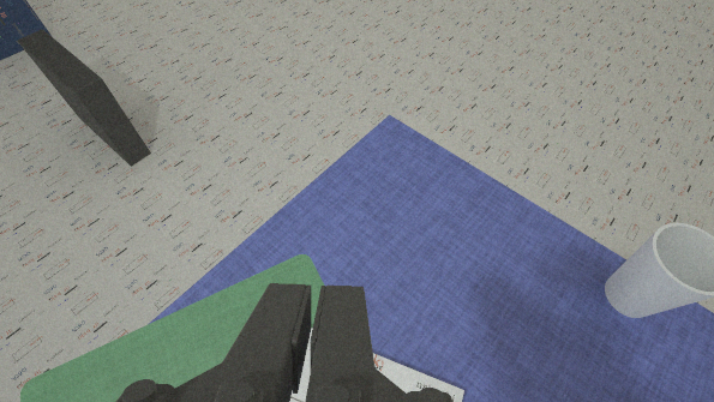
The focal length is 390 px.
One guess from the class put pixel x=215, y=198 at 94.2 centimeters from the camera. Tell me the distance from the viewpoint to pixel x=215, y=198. 134.9 centimeters
